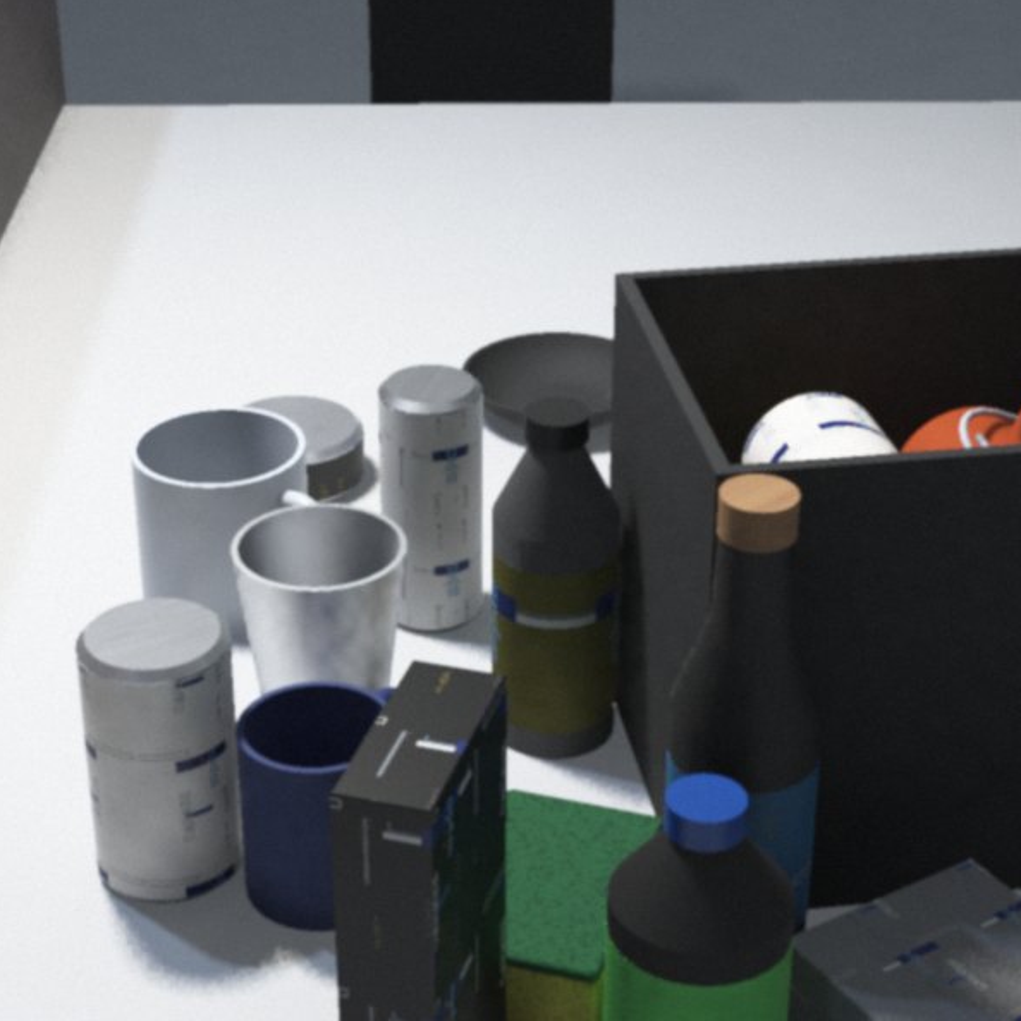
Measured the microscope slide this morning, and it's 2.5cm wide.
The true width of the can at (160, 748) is 6cm.
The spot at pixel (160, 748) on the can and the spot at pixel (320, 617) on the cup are 12cm apart.
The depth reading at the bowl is 148cm.
